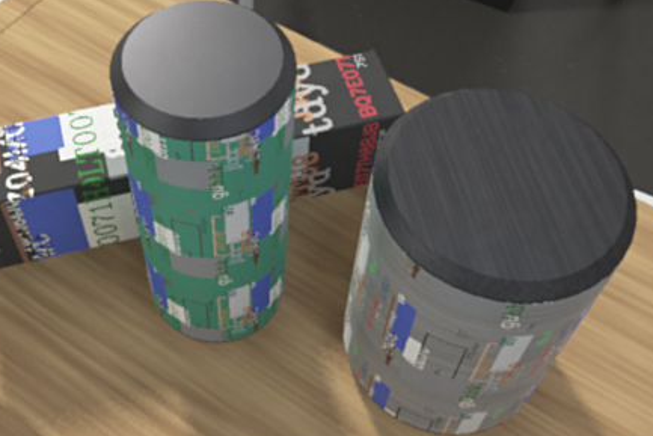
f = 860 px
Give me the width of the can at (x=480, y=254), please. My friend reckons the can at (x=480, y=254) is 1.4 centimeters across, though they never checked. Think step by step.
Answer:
Distance: about 24.7 cm
Endpoints: (370, 188), (575, 328)
Span in pixels = sqrt((575 - 370)^2 + (328 - 188)^2) = 248 px
Actual span = distance * span in pixels / focal length = 24.7 * 248 / 860 = 7.1 cm
